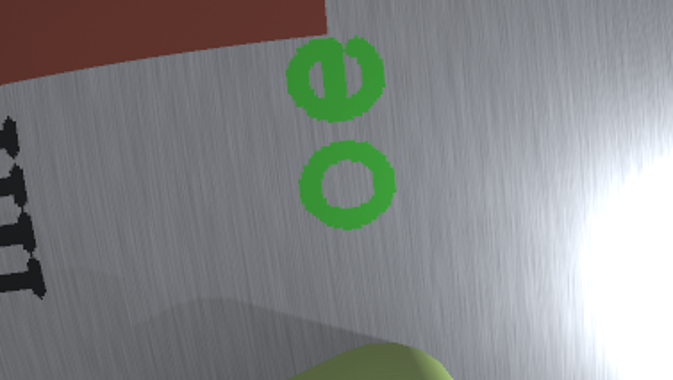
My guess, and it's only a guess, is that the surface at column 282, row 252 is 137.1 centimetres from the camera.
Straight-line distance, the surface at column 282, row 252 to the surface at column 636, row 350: 9.4 centimetres.
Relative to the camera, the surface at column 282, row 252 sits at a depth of 14.4 centimetres.
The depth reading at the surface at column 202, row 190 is 14.1 centimetres.
